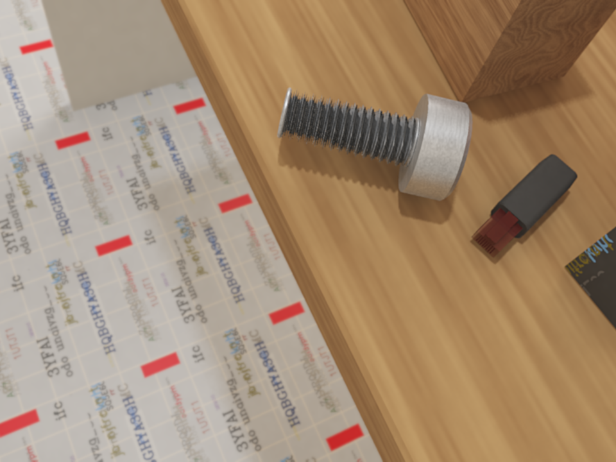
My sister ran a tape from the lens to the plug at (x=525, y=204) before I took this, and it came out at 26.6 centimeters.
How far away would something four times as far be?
106.4 centimeters
